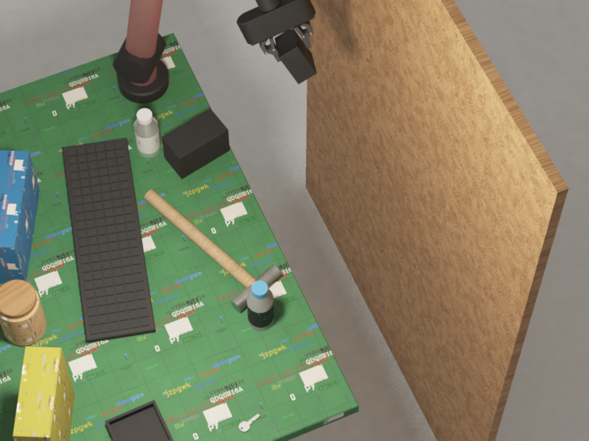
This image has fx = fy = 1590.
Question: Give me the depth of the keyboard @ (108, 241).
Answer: 3.07 m

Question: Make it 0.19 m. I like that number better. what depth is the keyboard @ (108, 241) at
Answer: 3.07 m

